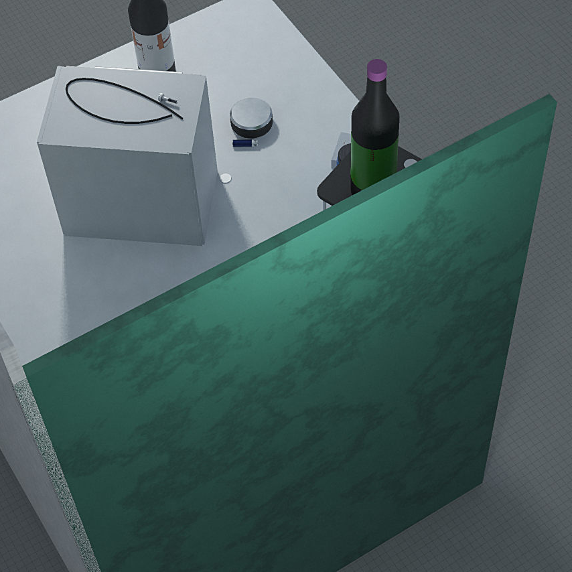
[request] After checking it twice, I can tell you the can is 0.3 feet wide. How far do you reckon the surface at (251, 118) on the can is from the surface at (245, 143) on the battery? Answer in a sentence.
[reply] It comes to 0.2 feet.
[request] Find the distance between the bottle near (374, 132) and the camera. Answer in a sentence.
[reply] The depth is 7.6 feet.
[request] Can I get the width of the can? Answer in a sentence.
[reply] That's given as 0.3 feet.
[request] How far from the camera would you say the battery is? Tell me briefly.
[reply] Depth: 9.8 feet.
